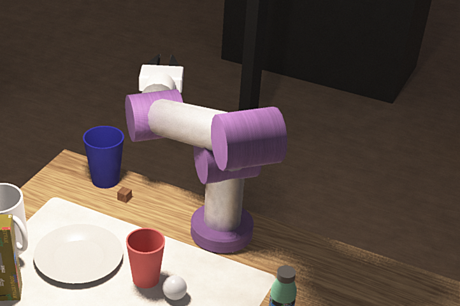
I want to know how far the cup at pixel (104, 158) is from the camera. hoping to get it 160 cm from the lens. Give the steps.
Physical size ~ 12.8 cm
Edge pixels: (101, 125), (113, 186)
Size in the image = sqrt((113 - 101)**2 + (186 - 125)**2) = 62 px
Focal length ~ 800 px
Depth = focal length * physical size / size in the image = 800 * 12.8 / 62 = 165.2 cm
